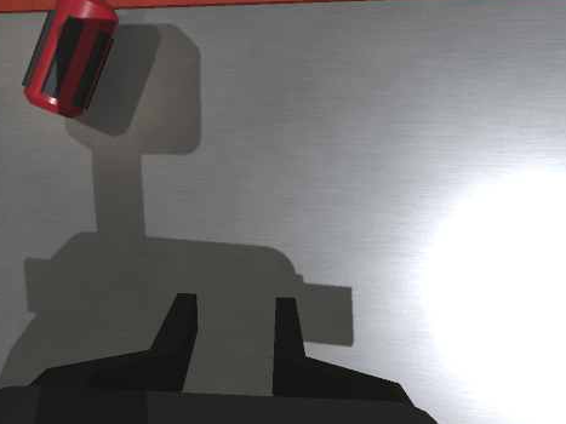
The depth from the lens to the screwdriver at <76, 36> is 0.18 metres.
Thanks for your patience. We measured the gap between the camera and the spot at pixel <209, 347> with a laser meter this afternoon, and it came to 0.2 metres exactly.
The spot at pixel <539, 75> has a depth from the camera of 0.18 metres.
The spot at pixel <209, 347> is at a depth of 0.2 metres.
